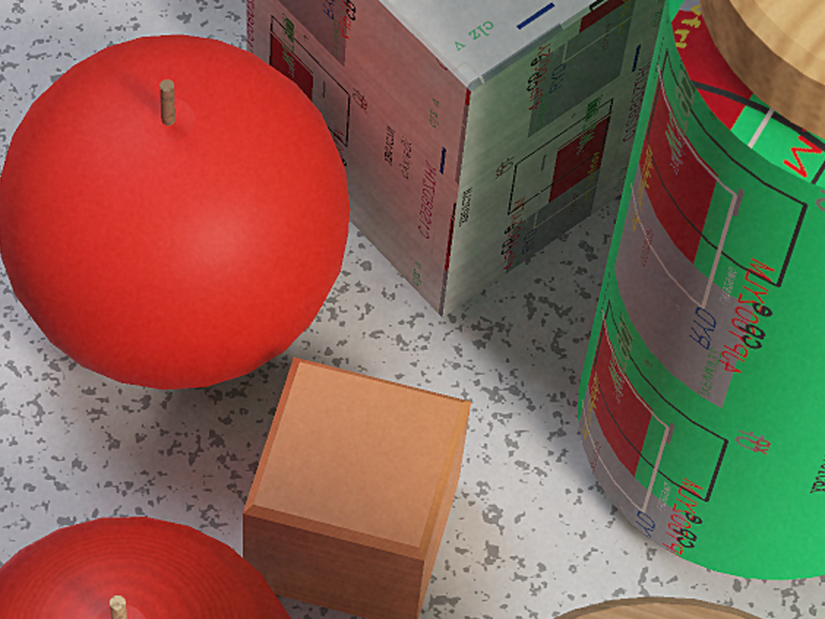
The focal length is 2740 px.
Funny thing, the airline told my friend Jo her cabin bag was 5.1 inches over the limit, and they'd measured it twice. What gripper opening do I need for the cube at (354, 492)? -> 1.3 inches
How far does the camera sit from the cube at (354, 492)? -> 18.8 inches
